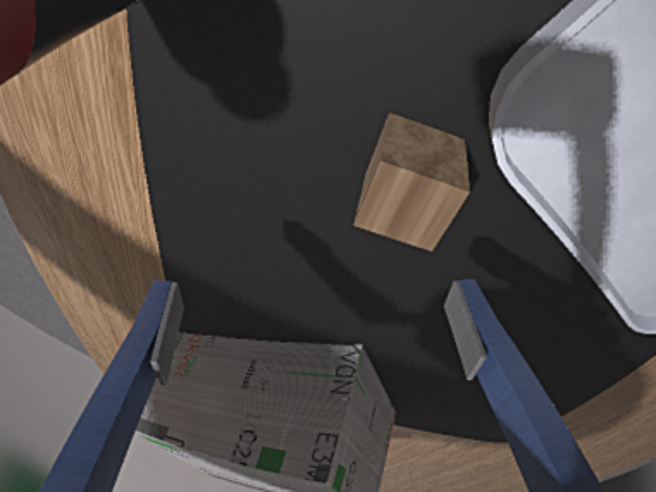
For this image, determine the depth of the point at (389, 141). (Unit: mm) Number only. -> 132
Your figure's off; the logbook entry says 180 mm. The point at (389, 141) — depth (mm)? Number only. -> 180
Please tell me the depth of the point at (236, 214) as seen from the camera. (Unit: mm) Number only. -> 278
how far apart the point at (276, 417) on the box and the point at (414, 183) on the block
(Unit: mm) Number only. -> 259
